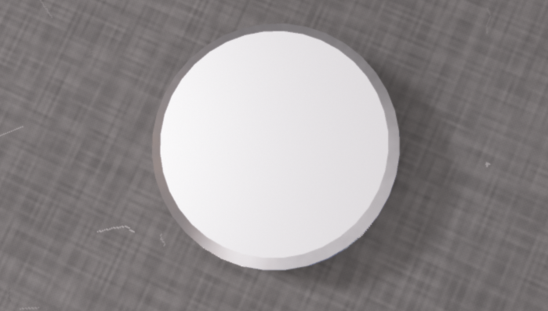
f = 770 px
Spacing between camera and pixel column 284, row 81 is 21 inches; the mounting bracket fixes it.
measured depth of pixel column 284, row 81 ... 21 inches
